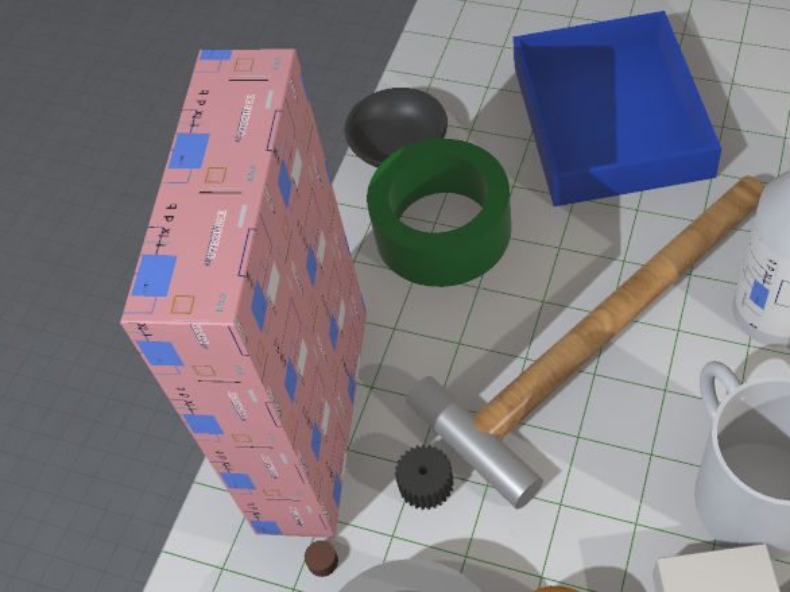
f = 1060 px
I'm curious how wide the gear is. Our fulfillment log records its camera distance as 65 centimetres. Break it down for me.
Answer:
Distance ≈ 65.0 cm (as stated)
Endpoints: (396, 482), (450, 471)
Size in pixels = √((450 - 396)² + (482 - 471)²) = 55 px
True size = distance · size in pixels / focal length = 65.0 · 55 / 1060 = 3.4 cm
